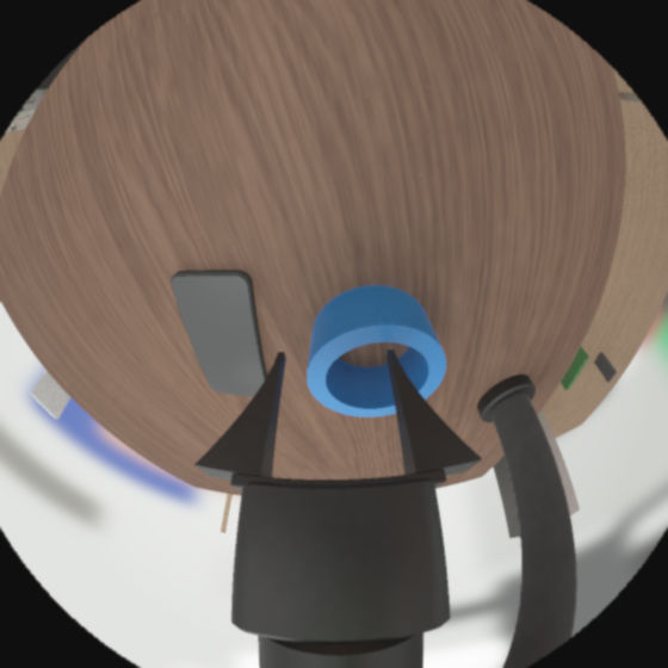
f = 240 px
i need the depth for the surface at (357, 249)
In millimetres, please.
156
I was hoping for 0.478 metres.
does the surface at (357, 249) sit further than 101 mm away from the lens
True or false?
true
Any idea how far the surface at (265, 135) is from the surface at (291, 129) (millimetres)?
16
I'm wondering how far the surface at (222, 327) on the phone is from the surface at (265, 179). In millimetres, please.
124
